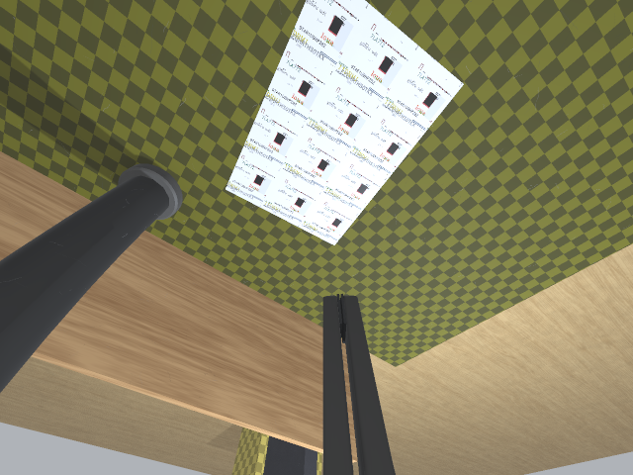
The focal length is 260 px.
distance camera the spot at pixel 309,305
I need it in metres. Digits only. 0.567
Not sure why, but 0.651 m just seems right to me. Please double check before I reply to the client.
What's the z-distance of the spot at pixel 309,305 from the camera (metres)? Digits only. 0.567
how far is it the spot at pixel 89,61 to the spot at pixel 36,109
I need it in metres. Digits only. 0.117
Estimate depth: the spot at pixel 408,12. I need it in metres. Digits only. 0.289
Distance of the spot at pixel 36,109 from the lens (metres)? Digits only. 0.358
